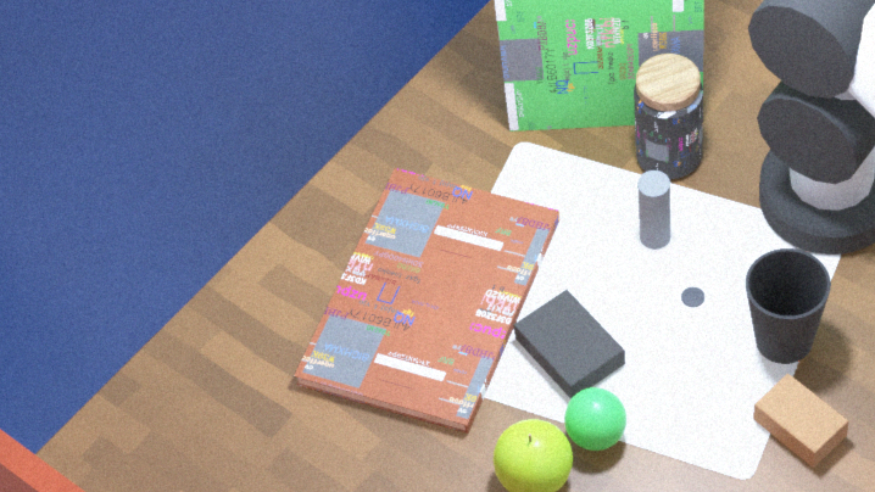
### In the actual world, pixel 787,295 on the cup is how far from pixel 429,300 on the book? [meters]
Looks like 0.32m.

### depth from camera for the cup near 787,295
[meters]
Depth: 1.87m.

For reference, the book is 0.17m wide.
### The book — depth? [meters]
The camera is 1.94m from the book.

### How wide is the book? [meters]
That's given as 0.17m.

